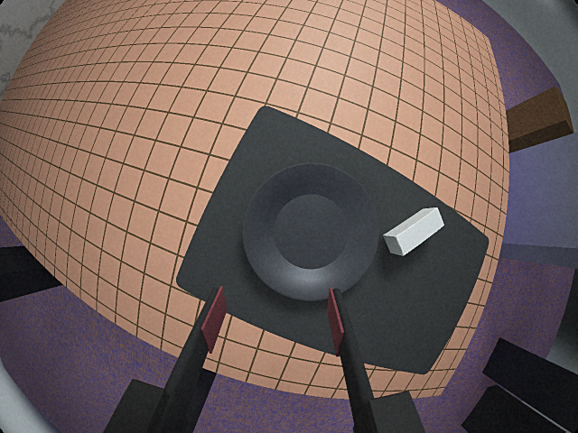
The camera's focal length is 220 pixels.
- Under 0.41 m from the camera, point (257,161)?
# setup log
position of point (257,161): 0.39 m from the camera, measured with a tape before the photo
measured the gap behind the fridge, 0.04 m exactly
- Yes
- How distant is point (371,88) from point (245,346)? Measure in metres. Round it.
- About 0.59 m
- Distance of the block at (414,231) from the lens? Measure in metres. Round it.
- About 0.35 m
